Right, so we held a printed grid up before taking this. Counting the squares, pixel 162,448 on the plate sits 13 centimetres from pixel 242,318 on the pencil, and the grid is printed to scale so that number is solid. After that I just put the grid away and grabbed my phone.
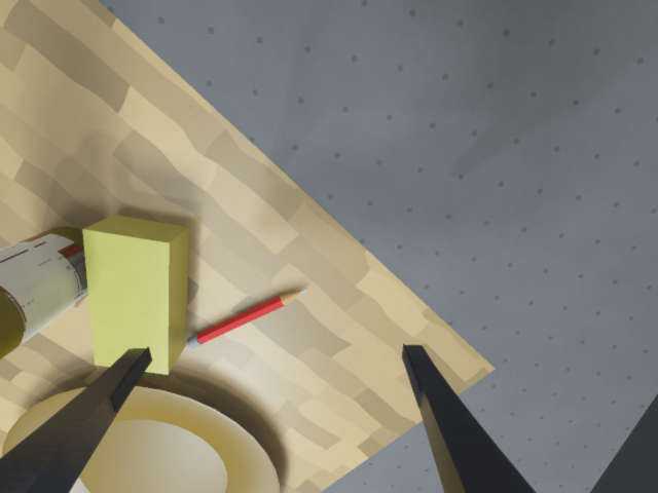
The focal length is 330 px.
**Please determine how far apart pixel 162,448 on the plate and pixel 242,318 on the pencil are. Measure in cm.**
13 centimetres

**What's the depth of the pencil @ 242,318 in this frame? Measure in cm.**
19.4 centimetres

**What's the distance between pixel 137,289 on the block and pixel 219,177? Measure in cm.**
7 centimetres

